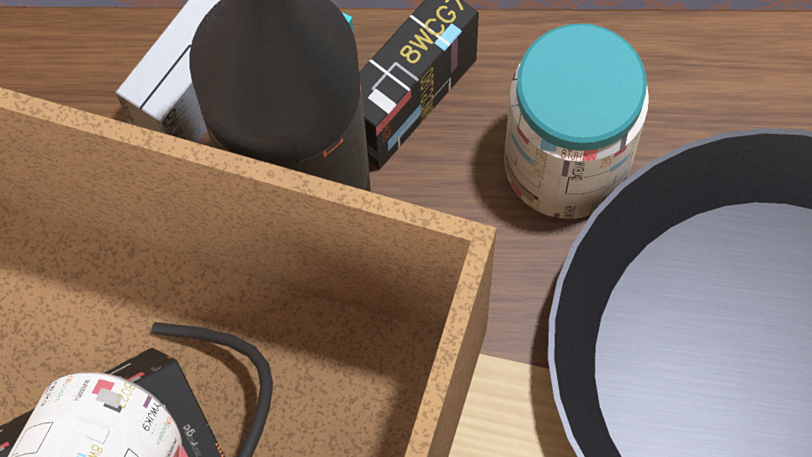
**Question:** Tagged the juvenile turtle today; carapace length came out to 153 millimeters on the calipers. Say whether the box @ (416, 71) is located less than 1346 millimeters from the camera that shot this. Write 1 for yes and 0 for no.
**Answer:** 1

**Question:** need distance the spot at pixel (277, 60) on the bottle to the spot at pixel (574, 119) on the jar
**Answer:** 177 millimeters.

